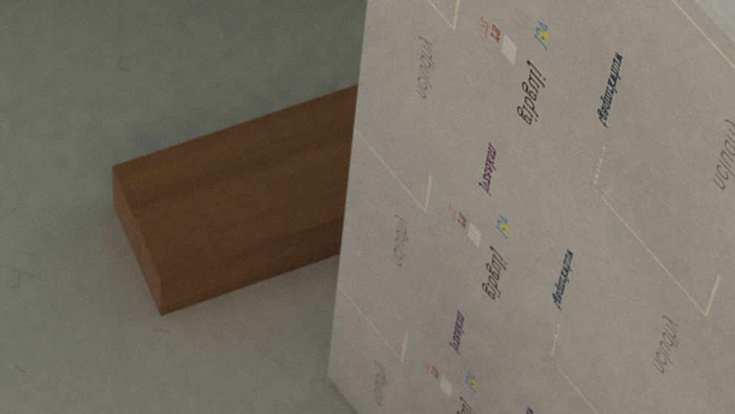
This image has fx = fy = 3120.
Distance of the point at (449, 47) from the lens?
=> 42.2 centimeters
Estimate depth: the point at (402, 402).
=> 52.1 centimeters
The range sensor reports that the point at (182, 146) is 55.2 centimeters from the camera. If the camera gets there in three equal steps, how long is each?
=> 18.4 centimeters
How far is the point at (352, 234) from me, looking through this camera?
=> 49.7 centimeters
